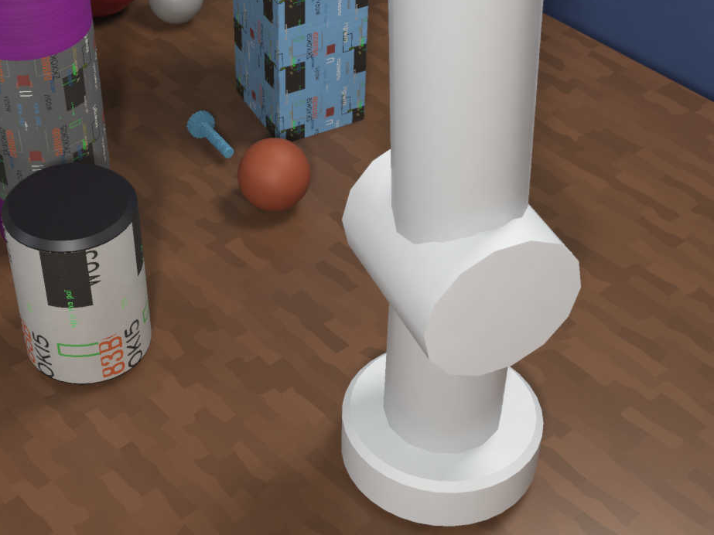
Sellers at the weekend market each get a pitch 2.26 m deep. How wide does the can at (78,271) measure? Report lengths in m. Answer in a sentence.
Width-wise, the can at (78,271) comes in at 0.072 m.
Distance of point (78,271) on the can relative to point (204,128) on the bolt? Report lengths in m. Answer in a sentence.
Measured point to point, point (204,128) on the bolt and point (78,271) on the can are 0.248 m apart.
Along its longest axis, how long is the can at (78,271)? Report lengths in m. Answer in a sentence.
Along its longest axis, the can at (78,271) measures 0.126 m.
